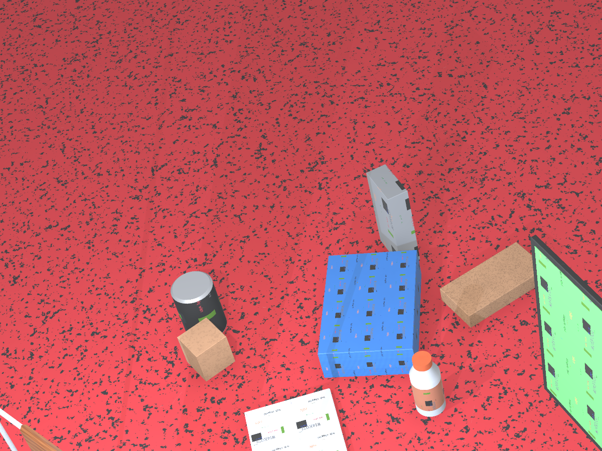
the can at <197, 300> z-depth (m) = 2
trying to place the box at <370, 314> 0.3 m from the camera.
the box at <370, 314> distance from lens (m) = 2
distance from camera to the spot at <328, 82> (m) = 2.6
